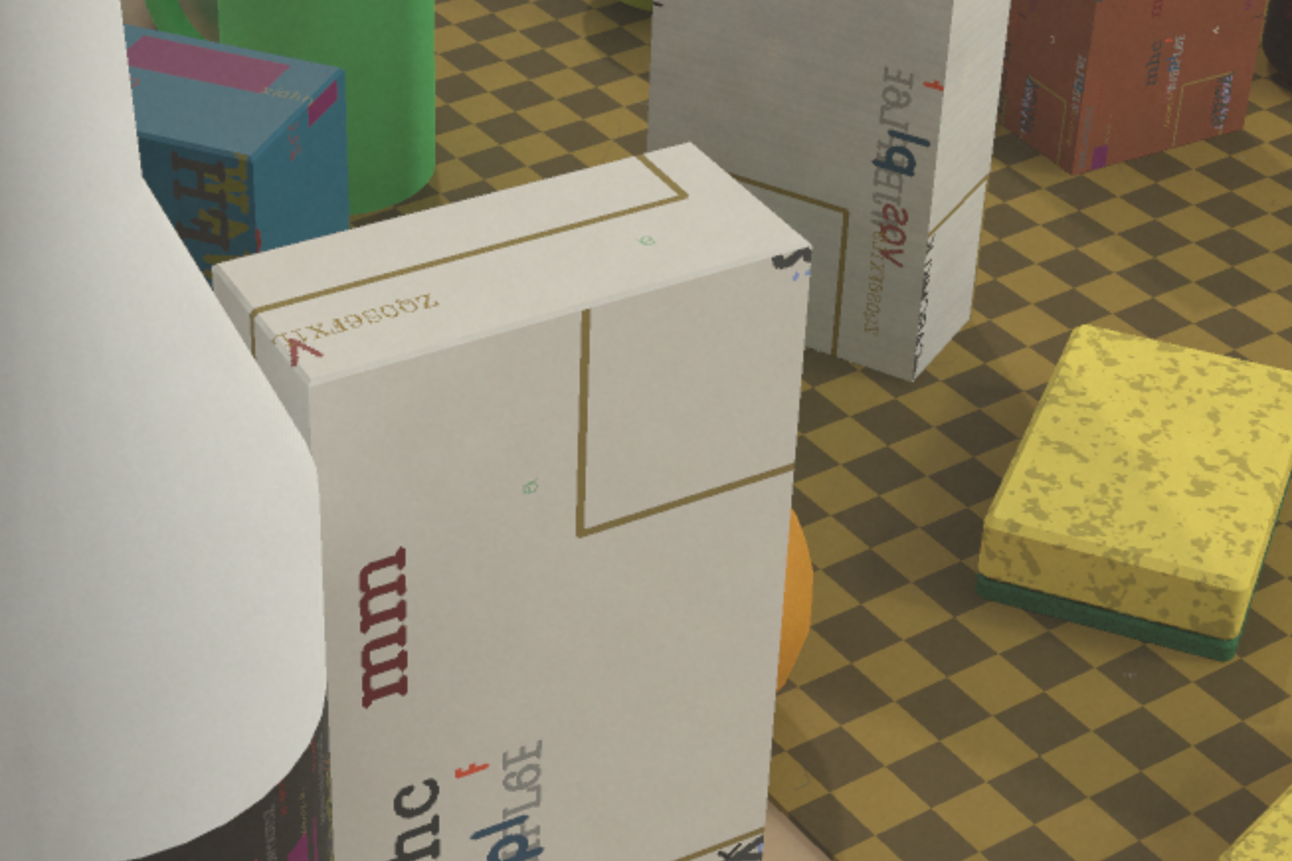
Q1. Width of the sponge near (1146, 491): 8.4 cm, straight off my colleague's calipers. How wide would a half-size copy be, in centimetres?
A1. That comes to 4.2 cm.

